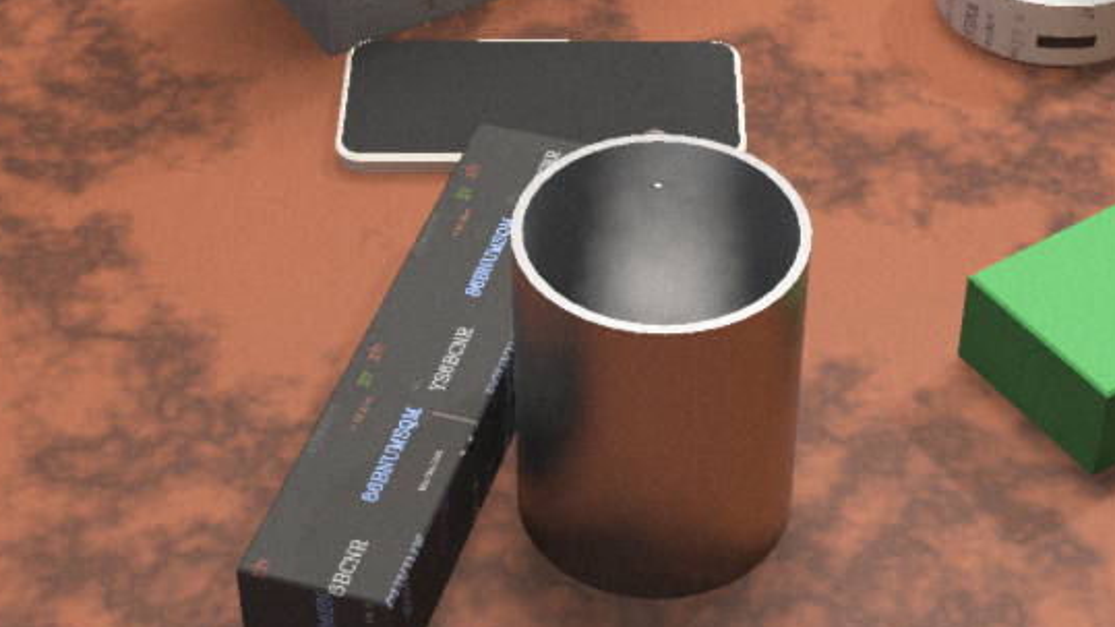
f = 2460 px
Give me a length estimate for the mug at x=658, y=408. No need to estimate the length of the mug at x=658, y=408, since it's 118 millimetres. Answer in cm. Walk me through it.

True span: about 11.8 cm (as stated)
There's nothing to calculate: the length is 11.8 cm.
